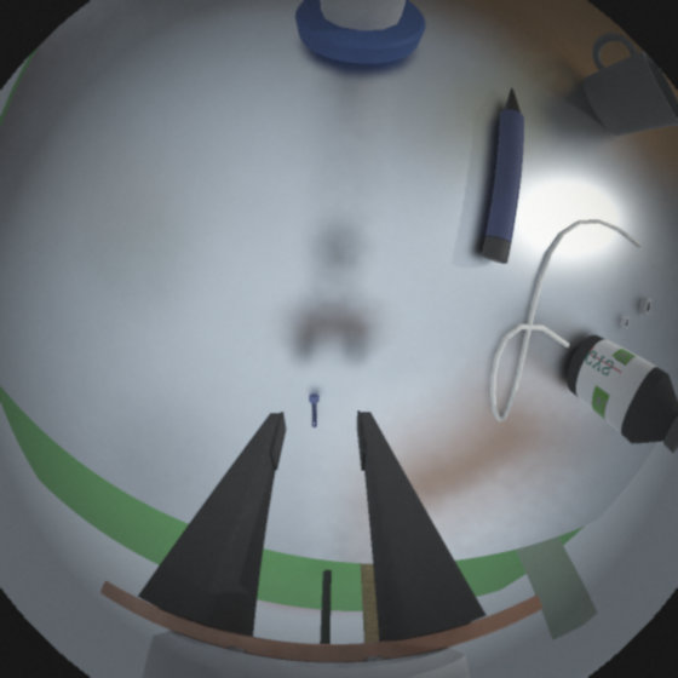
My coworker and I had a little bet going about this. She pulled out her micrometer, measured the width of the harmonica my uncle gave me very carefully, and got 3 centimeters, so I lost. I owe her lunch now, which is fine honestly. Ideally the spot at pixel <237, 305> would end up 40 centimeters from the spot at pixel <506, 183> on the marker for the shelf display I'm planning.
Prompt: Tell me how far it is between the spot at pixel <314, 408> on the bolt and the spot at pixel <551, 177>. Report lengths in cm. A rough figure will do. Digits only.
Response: 26

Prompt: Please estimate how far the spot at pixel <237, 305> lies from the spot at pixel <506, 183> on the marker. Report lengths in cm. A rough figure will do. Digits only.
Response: 19

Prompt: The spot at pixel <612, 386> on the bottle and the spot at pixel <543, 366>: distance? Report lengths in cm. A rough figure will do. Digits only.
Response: 7

